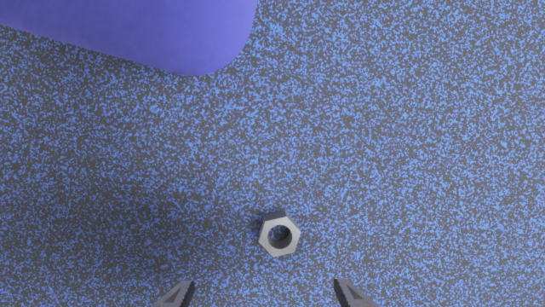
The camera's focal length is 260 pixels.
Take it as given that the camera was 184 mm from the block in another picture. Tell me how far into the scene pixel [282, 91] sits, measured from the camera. Around 137 mm.
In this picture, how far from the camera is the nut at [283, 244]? Around 138 mm.
